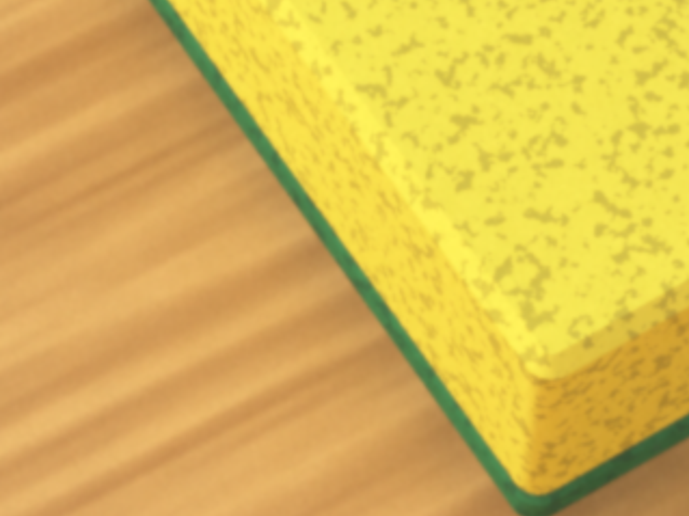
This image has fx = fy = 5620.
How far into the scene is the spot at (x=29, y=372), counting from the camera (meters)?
0.643 m.
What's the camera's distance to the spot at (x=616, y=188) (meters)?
0.612 m.
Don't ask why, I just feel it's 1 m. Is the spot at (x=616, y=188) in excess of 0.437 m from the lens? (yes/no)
Yes.
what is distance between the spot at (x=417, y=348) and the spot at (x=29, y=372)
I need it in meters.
0.045 m.
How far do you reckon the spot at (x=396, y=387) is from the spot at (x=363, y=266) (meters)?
0.015 m.
